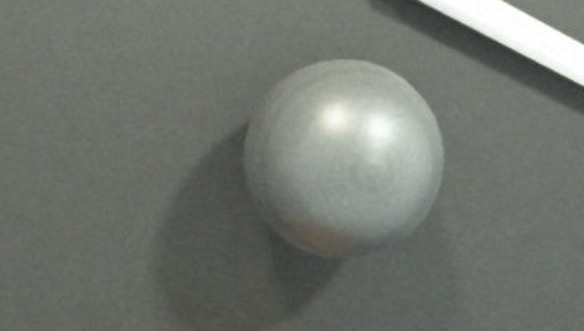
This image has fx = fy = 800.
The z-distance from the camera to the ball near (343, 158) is 150 mm.
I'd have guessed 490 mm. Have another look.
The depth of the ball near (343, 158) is 150 mm.
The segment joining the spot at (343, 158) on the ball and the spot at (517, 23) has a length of 68 mm.
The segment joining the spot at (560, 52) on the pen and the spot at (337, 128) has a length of 74 mm.
